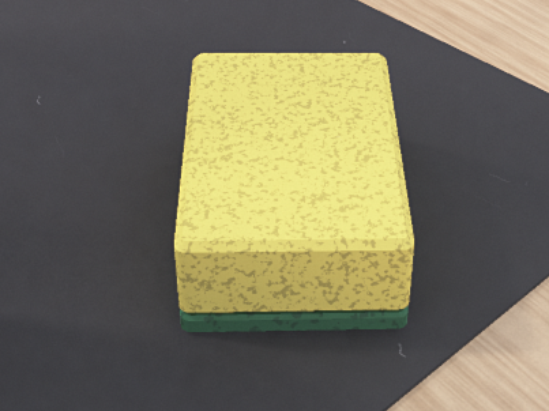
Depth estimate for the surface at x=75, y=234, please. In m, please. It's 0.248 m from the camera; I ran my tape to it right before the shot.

0.248 m

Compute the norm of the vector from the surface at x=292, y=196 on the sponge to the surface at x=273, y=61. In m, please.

~0.05 m

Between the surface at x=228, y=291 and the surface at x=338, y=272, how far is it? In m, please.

~0.022 m

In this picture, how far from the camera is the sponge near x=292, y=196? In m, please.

~0.22 m

